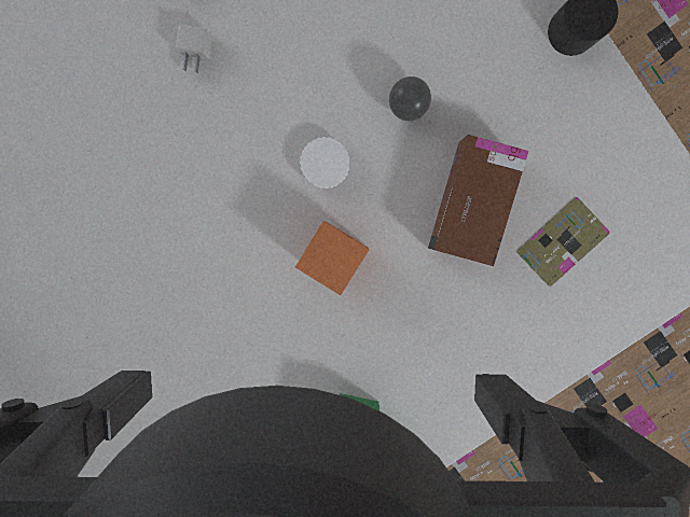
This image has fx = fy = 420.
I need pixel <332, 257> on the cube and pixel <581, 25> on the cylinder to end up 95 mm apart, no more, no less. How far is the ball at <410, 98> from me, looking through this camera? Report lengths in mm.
about 404 mm

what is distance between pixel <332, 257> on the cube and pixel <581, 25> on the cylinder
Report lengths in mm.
about 326 mm

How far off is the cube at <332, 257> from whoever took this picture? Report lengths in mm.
about 408 mm

